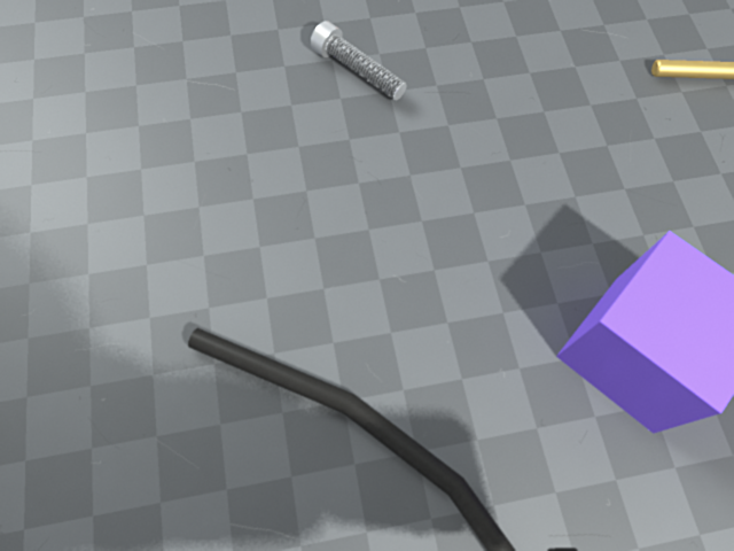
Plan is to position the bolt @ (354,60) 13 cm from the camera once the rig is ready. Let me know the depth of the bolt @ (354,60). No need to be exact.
approximately 23 cm
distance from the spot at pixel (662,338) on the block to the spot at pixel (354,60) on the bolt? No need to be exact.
approximately 15 cm
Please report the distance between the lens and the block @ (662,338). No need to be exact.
approximately 16 cm
